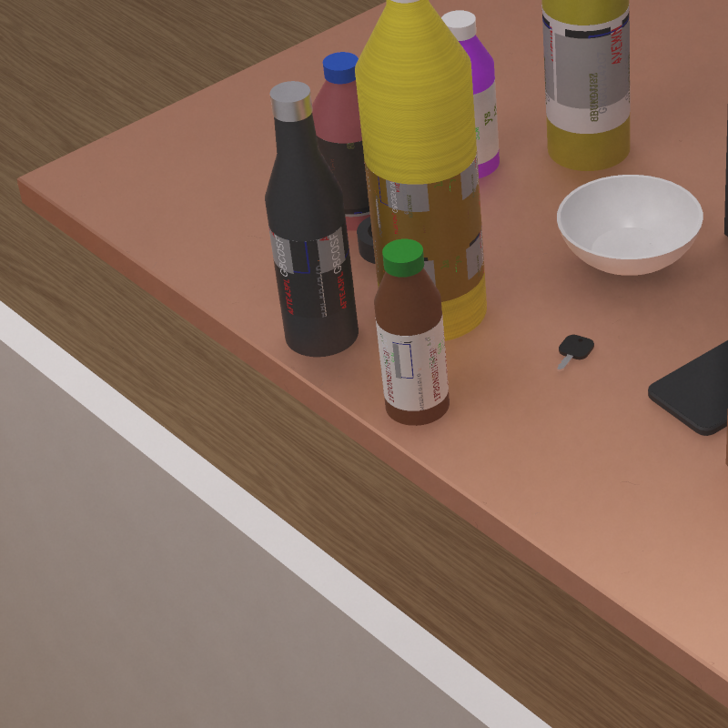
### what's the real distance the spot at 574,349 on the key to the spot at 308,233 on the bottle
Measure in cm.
About 23 centimetres

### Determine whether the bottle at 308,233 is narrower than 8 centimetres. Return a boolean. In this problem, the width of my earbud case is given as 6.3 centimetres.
True

